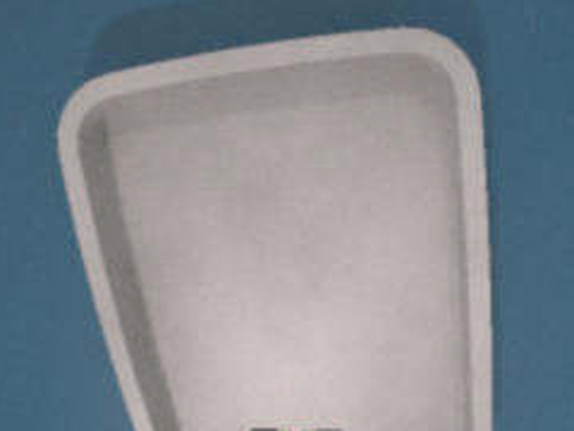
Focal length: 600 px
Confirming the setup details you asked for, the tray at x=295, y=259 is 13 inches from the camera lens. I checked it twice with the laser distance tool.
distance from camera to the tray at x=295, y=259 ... 13 inches
